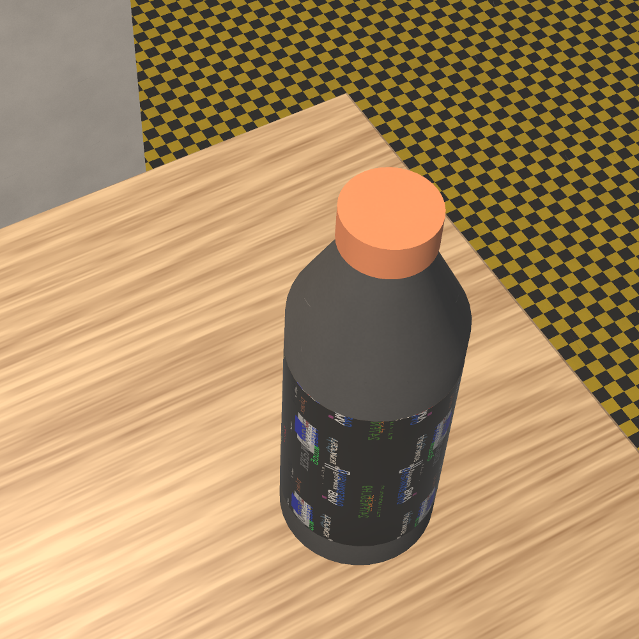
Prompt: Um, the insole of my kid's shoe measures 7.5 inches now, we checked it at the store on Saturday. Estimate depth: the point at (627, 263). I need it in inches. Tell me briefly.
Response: About 58.3 inches.

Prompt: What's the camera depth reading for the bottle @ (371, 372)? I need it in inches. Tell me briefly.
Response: It's 16.1 inches away.

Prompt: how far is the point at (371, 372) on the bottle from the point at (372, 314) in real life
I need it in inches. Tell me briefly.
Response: The distance is about 0.8 inches.

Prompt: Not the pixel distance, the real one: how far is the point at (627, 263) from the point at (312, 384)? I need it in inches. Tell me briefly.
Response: About 43.7 inches.

